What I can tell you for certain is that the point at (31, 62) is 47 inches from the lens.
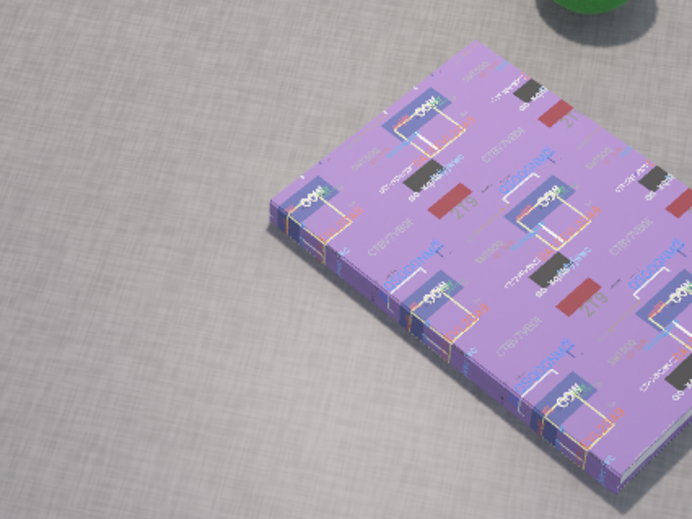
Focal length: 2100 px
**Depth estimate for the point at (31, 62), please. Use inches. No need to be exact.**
47 inches.

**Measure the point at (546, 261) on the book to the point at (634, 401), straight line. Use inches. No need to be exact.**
About 4 inches.

